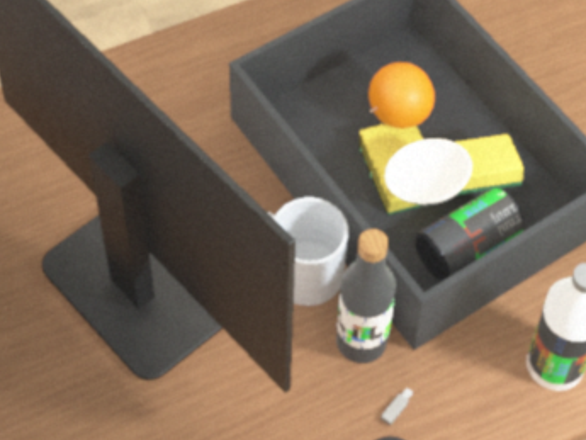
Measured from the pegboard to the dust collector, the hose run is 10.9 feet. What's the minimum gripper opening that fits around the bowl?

Roughly 0.3 feet.

